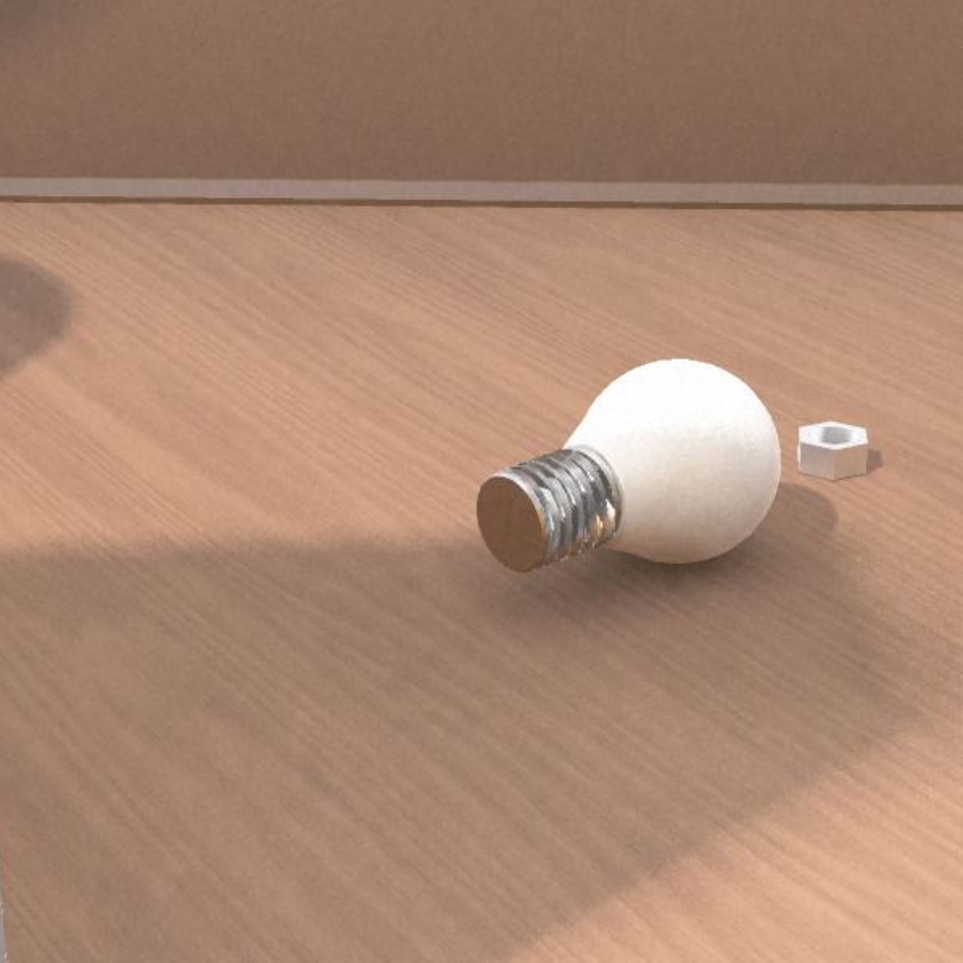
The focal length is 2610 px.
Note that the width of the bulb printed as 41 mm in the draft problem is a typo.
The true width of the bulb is 24 mm.
